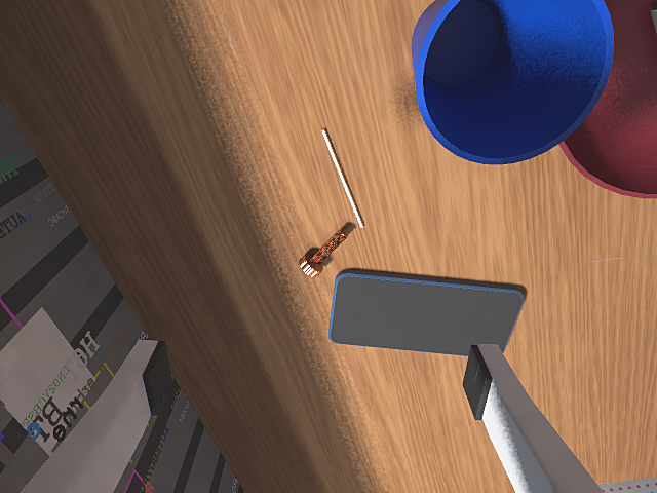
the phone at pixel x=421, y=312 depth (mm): 369
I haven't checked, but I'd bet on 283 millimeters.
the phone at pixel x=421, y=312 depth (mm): 369
